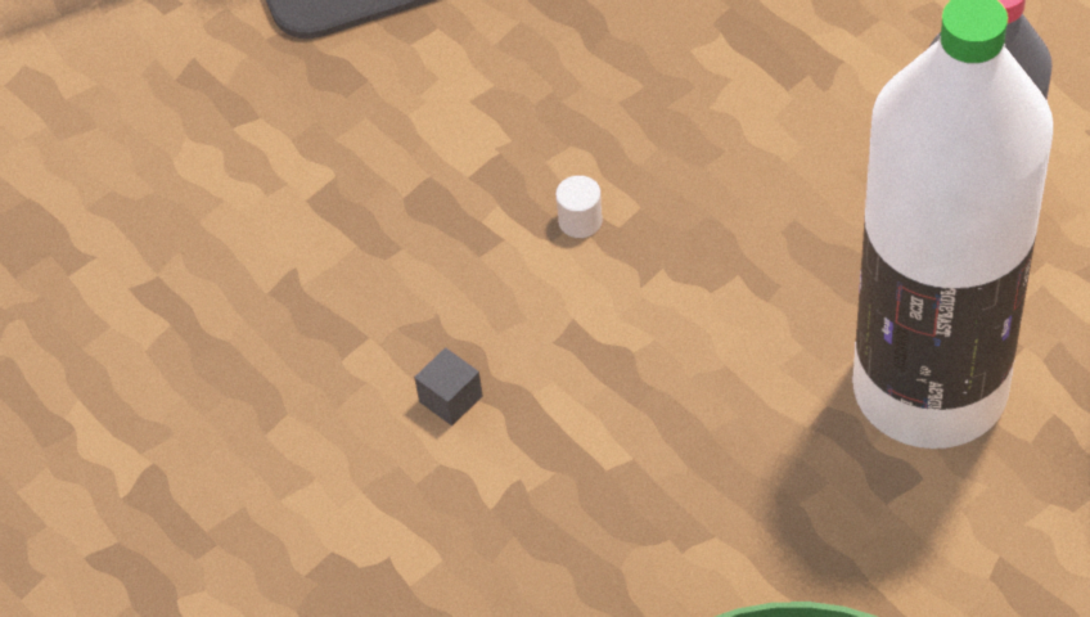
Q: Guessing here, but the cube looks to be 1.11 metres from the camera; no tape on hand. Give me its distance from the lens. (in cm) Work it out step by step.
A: Real size ≈ 3.5 cm
Edges: (427, 407), (470, 365)
Size in pixels = √((470 − 427)² + (407 − 365)²) = 60 px
Focal length ≈ 2480 px
Depth = focal length × real size / size in pixels = 2480 × 3.5 / 60 = 144.7 cm
